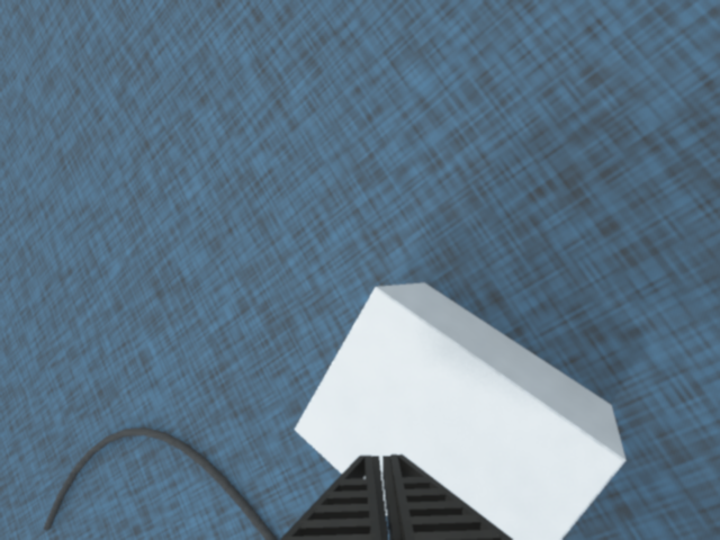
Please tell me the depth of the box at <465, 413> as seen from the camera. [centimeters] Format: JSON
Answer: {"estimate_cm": 17.4}
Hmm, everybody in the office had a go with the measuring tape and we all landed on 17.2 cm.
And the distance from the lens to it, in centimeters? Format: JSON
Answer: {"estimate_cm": 17.2}
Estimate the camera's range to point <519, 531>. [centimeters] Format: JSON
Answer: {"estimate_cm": 16.3}
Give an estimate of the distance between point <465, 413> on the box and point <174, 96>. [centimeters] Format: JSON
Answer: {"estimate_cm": 31.5}
